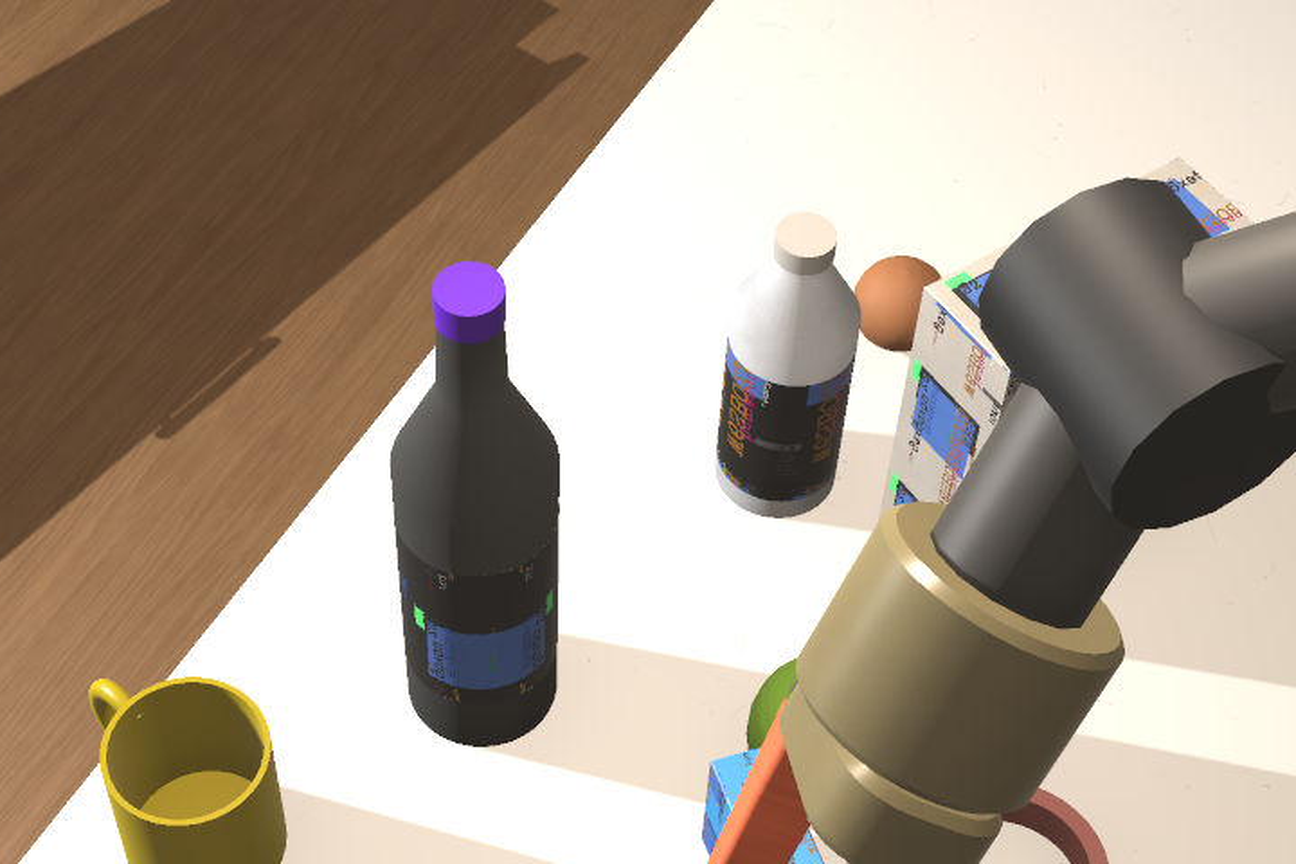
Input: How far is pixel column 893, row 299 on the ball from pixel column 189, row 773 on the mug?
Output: 45.9 cm
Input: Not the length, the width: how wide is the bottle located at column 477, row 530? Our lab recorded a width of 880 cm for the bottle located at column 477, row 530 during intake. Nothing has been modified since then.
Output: I think there's been a mix-up: it looks like 7.4 cm, not 880 cm.
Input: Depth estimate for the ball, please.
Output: 128.4 cm
